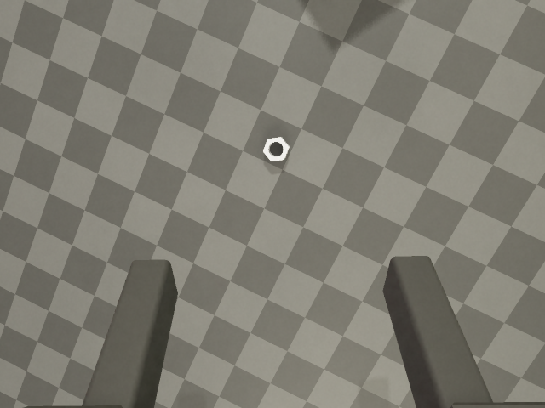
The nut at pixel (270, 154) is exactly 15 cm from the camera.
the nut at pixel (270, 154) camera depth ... 15 cm
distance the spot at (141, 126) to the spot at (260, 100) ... 5 cm
